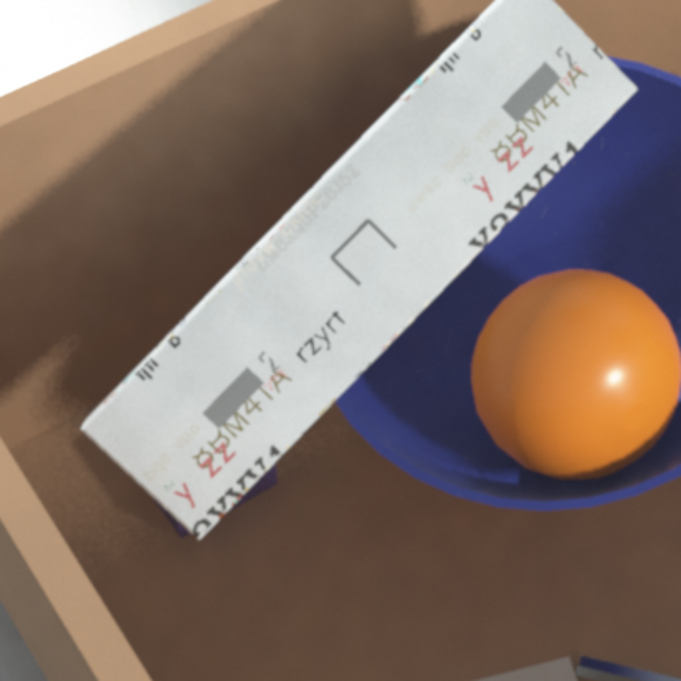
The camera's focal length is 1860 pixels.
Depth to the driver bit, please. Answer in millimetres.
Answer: about 652 mm
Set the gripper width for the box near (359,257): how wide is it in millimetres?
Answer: about 49 mm
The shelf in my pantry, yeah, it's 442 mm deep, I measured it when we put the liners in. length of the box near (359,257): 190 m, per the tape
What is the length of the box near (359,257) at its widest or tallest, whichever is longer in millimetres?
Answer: It looks closer to 189 mm, so I'd double-check that 190 m.
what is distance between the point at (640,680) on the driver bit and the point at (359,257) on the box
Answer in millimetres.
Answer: about 194 mm
